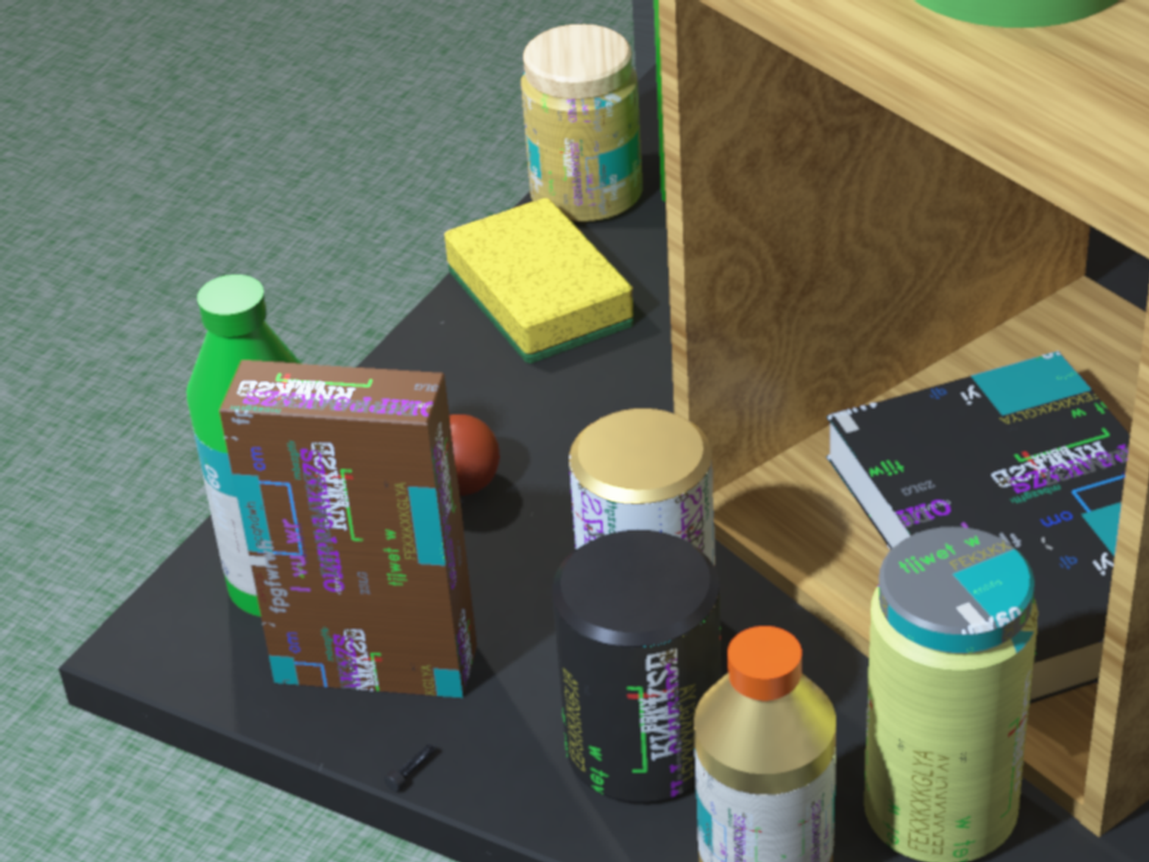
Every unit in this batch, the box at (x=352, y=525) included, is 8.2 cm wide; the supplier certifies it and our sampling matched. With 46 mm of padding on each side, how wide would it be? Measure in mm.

174 mm

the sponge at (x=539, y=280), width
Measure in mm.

62 mm

